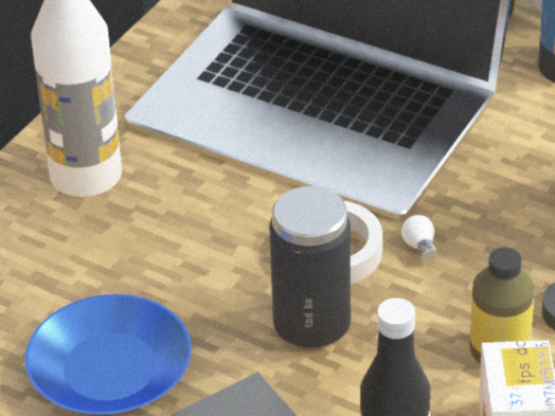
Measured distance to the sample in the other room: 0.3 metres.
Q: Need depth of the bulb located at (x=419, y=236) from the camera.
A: Roughly 2.05 metres
